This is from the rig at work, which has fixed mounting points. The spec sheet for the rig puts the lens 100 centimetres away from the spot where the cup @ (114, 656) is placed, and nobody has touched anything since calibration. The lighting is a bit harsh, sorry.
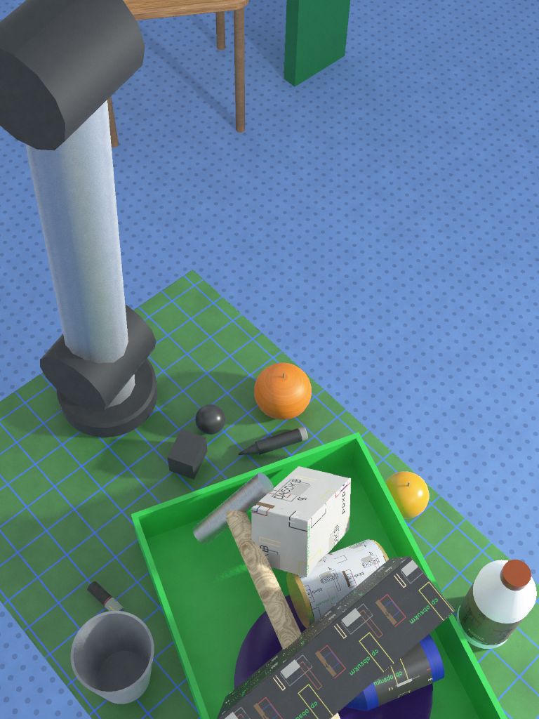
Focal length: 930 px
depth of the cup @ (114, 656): 100 centimetres
